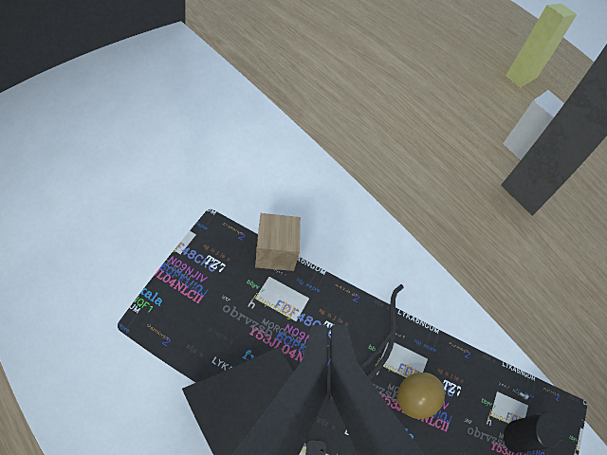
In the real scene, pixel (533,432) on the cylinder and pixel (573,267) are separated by 1495 millimetres, point to point.
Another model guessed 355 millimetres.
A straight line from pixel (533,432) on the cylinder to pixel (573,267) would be 1495 millimetres long.
